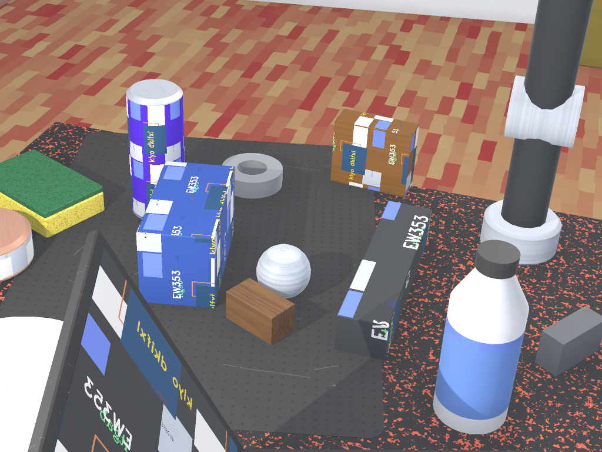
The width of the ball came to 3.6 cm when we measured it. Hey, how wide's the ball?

3.6 cm wide.

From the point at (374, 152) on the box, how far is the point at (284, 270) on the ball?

Straight line: 17.4 cm.

